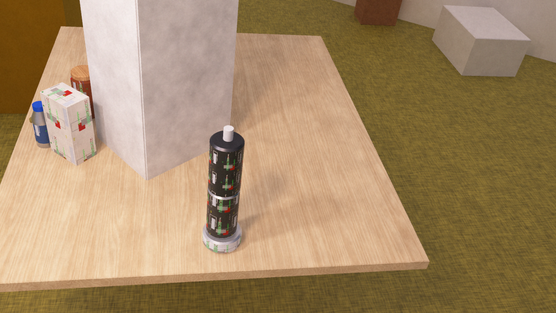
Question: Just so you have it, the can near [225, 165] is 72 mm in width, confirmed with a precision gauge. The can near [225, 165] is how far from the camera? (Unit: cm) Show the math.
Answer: Physical size ≈ 7.2 cm (given)
Opposite edges: (209, 163), (242, 165)
Size in pixels = √((242 − 209)² + (165 − 163)²) = 33 px
Focal length ≈ 510 px
Depth = focal length × physical size ÷ size in pixels = 510 × 7.2 ÷ 33 = 111.3 cm
